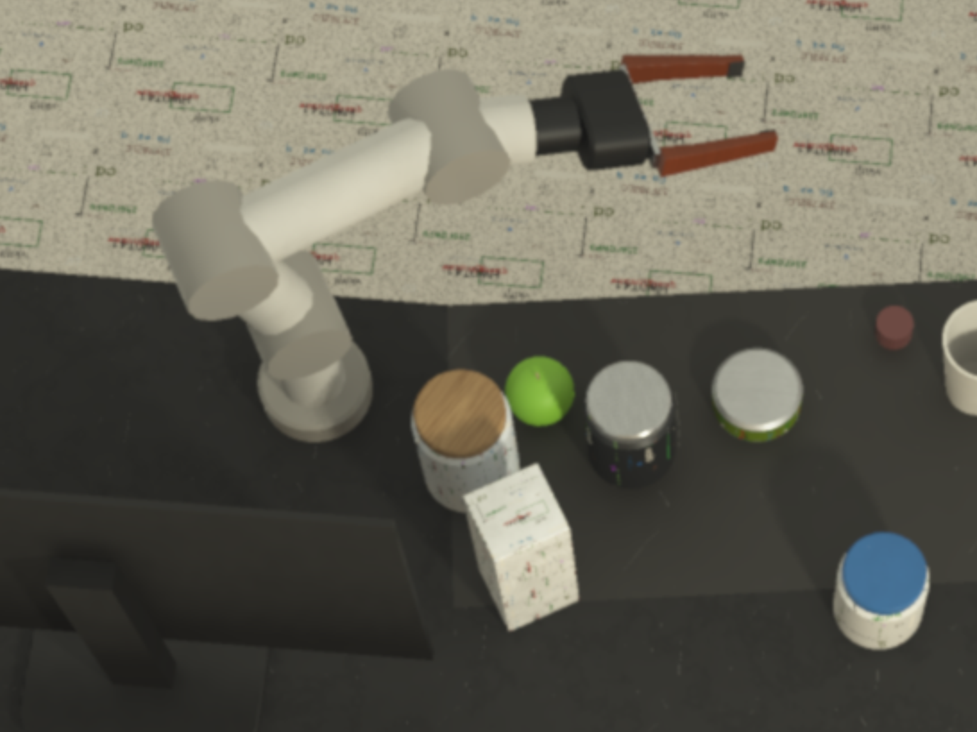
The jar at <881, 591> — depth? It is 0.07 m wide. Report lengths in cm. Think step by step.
Real size ≈ 7.0 cm (from the question)
Edge pixels: (838, 579), (925, 601)
Size in the image = √((925 − 838)² + (601 − 579)²) = 90 px
Focal length ≈ 2680 px
Depth = focal length × real size / size in the image = 2680 × 7.0 / 90 = 208.4 cm
